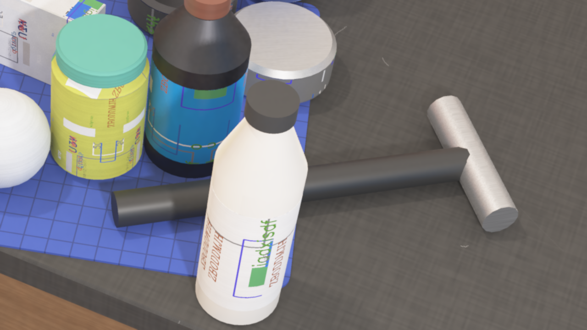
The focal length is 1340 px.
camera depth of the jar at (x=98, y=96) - 0.859 m
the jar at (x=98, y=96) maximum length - 0.114 m
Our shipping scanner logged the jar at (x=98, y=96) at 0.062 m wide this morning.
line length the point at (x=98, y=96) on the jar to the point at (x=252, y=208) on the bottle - 0.148 m
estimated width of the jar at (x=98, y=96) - 0.062 m
